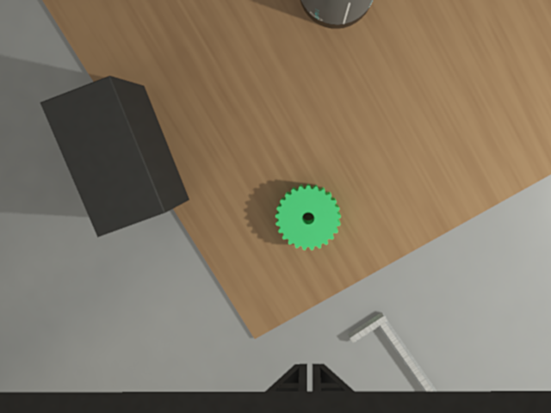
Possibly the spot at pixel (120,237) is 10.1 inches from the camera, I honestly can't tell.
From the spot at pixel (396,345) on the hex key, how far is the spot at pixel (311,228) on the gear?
About 4.4 inches apart.
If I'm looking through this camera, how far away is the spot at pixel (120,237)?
I'd estimate 15 inches.
